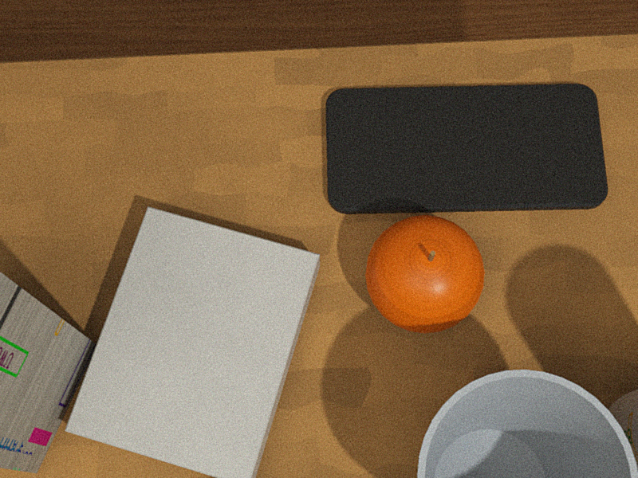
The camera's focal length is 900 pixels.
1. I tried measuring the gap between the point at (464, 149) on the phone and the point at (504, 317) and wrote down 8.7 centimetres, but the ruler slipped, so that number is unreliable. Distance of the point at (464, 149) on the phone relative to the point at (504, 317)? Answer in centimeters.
9.6
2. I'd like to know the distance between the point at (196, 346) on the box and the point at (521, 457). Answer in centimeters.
17.5
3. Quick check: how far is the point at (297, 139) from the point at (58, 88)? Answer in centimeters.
14.4
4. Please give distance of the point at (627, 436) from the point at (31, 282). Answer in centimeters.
31.7
